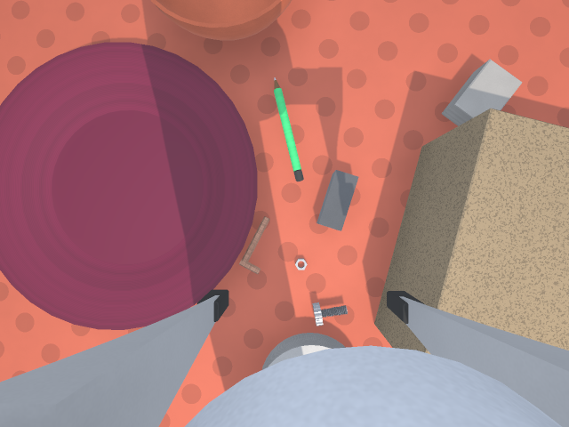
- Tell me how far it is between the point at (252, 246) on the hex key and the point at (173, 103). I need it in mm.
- 151 mm
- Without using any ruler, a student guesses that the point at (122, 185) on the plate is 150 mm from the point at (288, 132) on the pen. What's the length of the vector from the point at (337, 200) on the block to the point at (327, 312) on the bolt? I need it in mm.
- 99 mm
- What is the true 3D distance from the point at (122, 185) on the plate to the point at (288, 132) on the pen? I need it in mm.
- 165 mm
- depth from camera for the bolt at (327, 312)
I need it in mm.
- 231 mm
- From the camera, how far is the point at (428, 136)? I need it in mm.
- 243 mm
